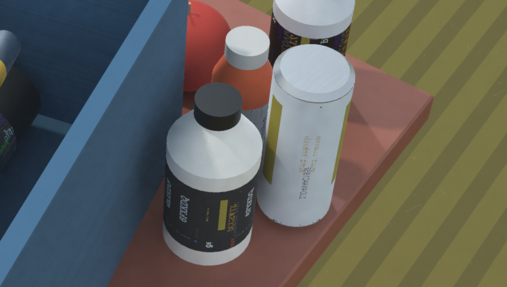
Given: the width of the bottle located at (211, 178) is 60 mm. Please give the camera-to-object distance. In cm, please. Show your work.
True size = 6.0 cm (as stated)
Edge pixels: (165, 171), (258, 176)
Size in pixels = √((258 − 165)² + (176 − 171)²) = 93 px
Focal length ≈ 1240 px
Distance = focal length × true size ÷ size in pixels = 1240 × 6.0 ÷ 93 = 80.0 cm
